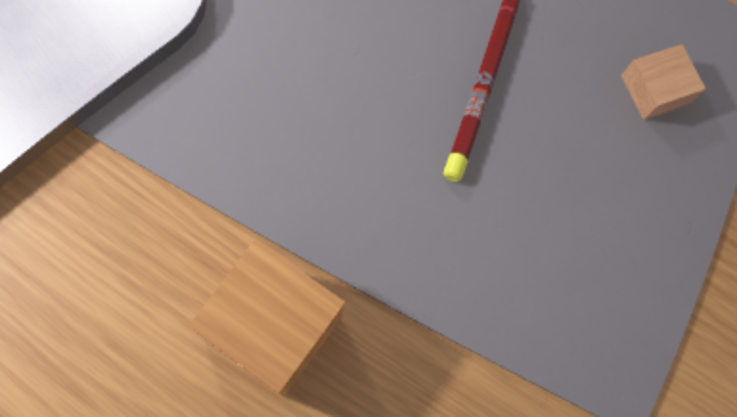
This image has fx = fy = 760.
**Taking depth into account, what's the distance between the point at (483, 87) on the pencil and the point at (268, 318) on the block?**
A straight line from the point at (483, 87) on the pencil to the point at (268, 318) on the block would be 132 mm long.

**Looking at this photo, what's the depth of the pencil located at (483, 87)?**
The pencil located at (483, 87) has a depth from the camera of 308 mm.

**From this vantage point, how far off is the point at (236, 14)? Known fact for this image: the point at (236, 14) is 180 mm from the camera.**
The depth of the point at (236, 14) is 180 mm.

